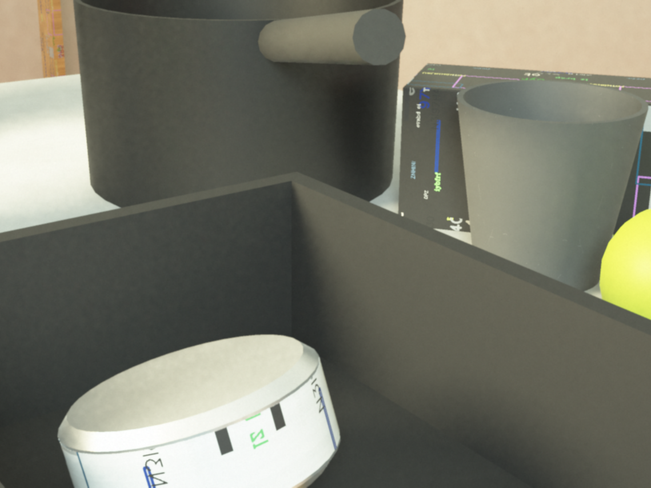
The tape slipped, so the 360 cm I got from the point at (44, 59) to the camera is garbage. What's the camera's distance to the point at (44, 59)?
Somewhere near 319.1 cm.
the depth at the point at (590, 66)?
Approximately 282.2 cm.
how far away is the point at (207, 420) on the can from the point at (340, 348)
roughly 14.7 cm
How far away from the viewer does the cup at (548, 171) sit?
50.7 cm from the camera.
